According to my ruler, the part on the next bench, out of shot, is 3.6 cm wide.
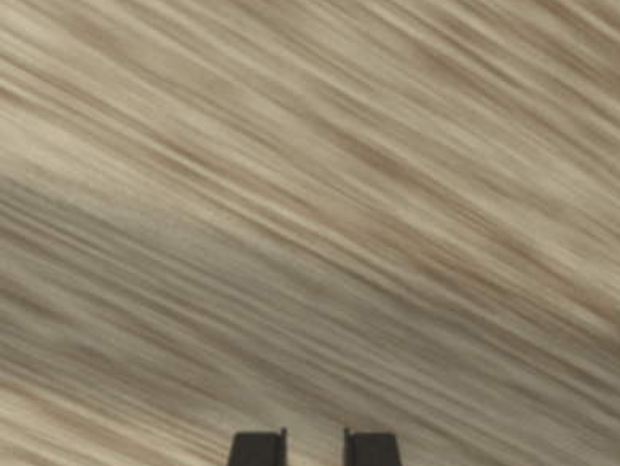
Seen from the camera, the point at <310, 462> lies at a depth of 23.2 cm.
